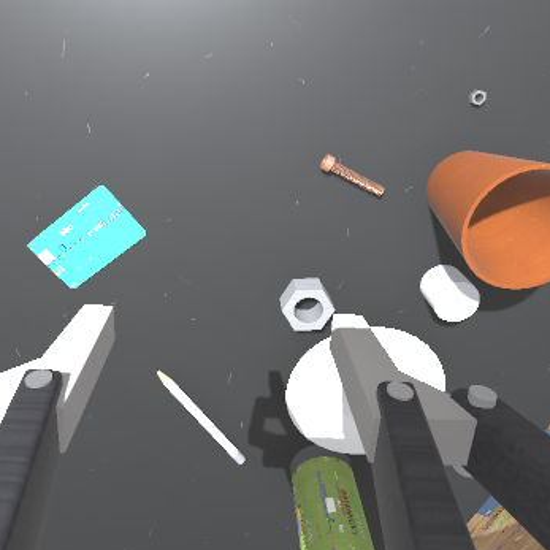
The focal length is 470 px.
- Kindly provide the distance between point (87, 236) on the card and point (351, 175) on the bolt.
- about 218 mm
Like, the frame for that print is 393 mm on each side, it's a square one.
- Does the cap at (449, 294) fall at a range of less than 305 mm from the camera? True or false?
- false
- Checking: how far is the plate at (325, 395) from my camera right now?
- about 468 mm
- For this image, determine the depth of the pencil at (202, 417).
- about 464 mm
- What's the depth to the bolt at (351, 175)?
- about 363 mm
